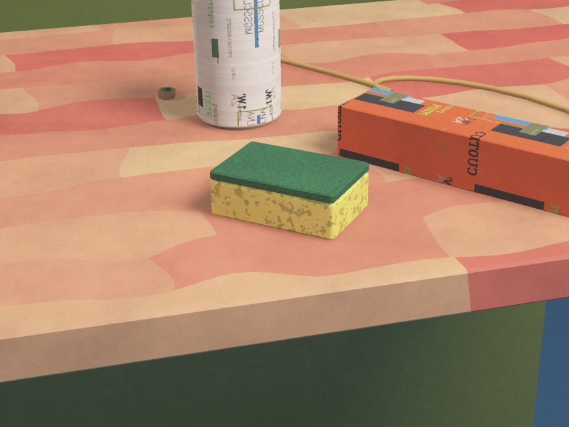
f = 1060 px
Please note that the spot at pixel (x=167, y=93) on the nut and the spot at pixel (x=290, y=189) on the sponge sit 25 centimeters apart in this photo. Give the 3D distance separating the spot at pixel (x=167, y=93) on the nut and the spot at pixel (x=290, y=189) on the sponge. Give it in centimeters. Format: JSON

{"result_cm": 25}

